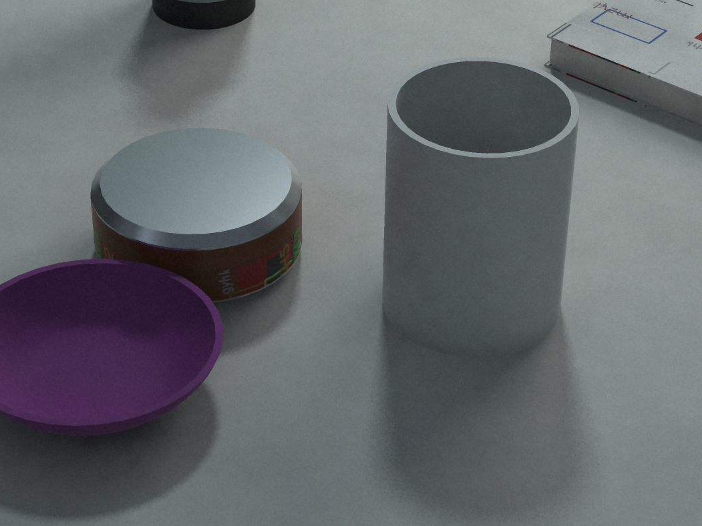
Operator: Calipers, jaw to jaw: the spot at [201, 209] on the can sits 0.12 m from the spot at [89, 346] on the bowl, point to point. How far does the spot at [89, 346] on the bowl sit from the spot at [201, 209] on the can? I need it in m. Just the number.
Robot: 0.12
